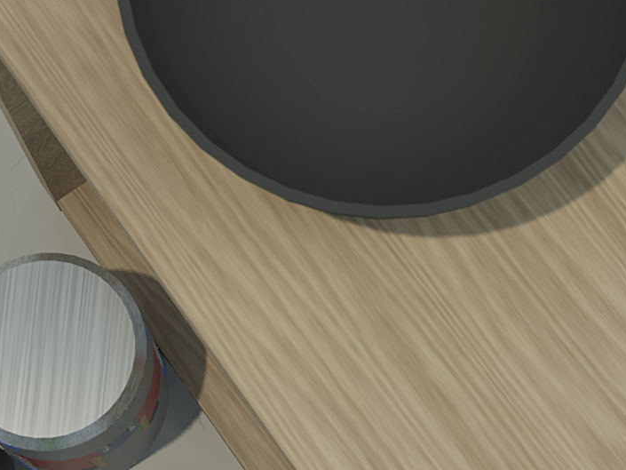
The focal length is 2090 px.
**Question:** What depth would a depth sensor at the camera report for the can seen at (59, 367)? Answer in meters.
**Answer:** Approx. 0.767 m.

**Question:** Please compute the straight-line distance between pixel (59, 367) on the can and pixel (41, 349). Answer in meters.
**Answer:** Approx. 0.009 m.

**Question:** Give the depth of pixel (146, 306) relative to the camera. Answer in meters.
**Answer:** Approx. 0.868 m.

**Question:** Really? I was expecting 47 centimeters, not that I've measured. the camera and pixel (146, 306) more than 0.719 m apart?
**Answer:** Yes.

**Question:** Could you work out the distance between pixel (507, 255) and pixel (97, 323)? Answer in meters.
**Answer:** Approx. 0.245 m.

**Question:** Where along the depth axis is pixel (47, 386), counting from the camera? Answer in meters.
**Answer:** Approx. 0.765 m.

